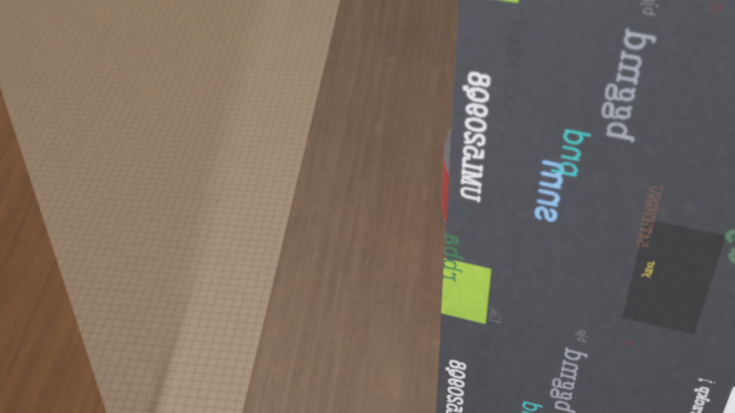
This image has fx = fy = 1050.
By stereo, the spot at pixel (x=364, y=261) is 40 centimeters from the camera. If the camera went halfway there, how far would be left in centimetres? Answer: 20 centimeters
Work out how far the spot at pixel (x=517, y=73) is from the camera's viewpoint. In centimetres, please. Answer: 18 centimeters
